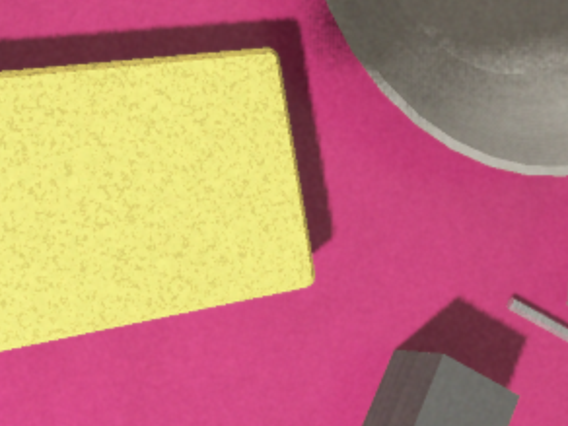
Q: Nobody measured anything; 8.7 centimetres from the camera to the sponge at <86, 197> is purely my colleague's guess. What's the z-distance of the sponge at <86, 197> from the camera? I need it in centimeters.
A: around 28.8 cm
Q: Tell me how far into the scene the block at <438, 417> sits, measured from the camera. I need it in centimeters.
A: around 32 cm
